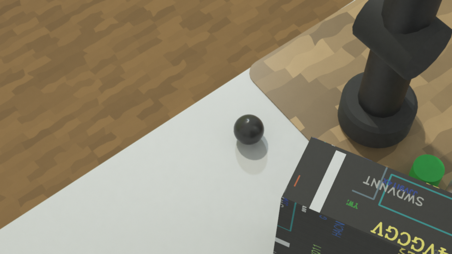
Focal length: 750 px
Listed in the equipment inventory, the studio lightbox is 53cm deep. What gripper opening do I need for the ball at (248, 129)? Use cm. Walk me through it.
Distance ≈ 72.1 cm
Endpoints: (233, 129), (263, 129)
Apparent size = 263 - 233 = 30 px
Actual size = distance × apparent size / focal length = 72.1 × 30 / 750 = 2.9 cm
